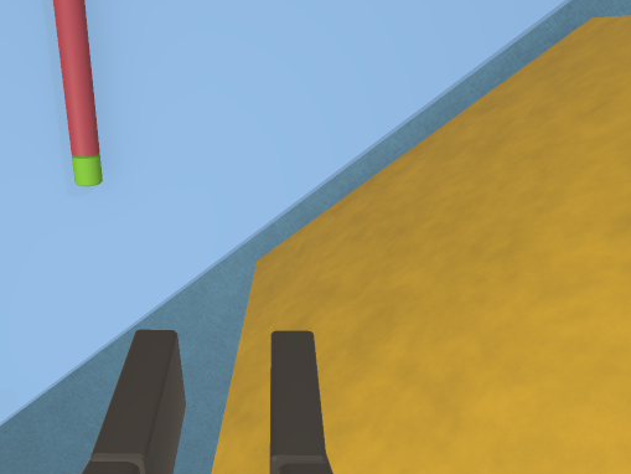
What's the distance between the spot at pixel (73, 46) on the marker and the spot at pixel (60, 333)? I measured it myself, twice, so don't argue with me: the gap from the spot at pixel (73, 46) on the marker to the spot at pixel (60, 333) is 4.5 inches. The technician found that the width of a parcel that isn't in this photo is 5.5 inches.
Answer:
4.5 inches
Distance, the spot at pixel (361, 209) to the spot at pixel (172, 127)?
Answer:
roughly 22.1 inches
